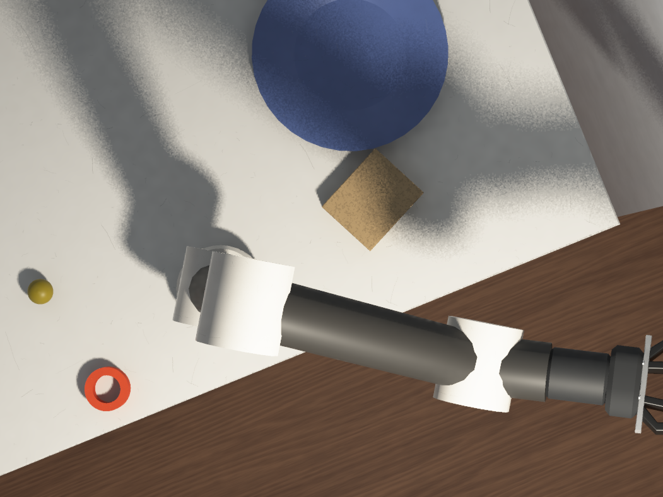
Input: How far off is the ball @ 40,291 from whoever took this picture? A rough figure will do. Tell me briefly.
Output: The camera is separated from the ball @ 40,291 by 2m.
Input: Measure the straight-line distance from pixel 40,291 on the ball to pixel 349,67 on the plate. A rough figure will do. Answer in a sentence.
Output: From pixel 40,291 on the ball to pixel 349,67 on the plate it is 0.4m.
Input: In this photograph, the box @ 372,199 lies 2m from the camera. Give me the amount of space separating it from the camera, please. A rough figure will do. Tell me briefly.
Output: The box @ 372,199 is at a depth of 2m.
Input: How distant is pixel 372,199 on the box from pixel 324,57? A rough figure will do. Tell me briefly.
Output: From pixel 372,199 on the box to pixel 324,57 it is 0.2m.
